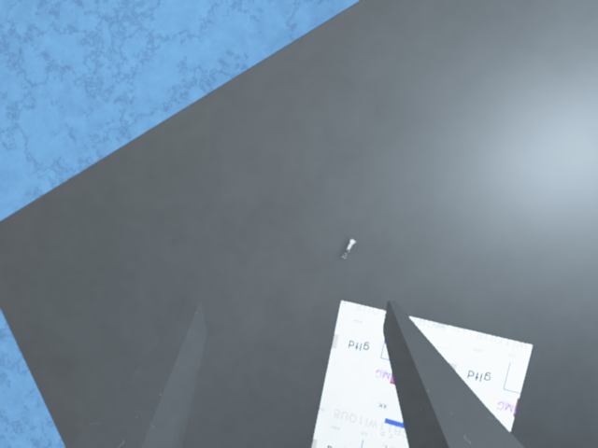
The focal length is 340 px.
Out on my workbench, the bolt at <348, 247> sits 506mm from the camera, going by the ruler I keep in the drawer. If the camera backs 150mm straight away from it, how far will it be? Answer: 656mm.
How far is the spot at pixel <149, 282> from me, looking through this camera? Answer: 572mm.
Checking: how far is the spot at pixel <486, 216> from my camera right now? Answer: 478mm.
